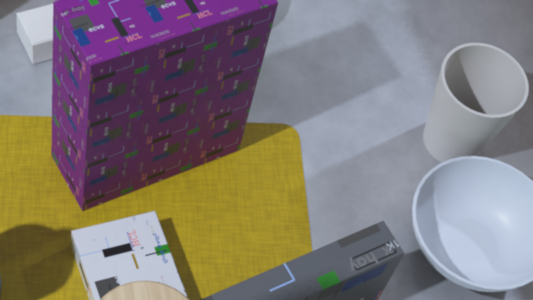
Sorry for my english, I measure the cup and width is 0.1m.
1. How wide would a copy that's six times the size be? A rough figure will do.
0.6m.
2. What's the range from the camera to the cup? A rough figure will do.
1.47m.
